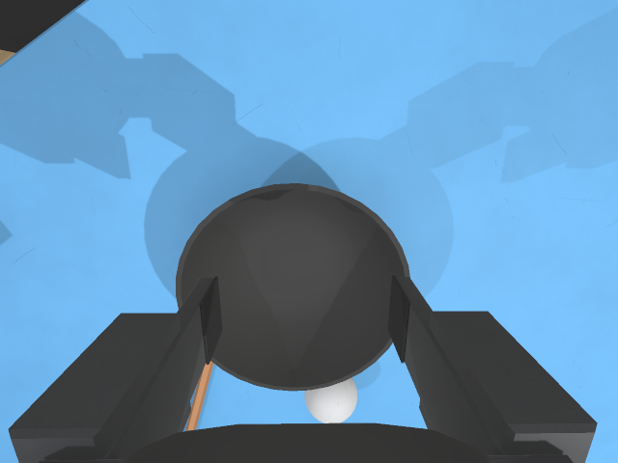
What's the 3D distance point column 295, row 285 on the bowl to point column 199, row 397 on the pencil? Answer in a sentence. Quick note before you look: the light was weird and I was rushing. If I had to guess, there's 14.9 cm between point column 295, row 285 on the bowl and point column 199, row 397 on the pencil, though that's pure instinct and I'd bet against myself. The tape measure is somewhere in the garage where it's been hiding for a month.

It comes to 12.6 cm.

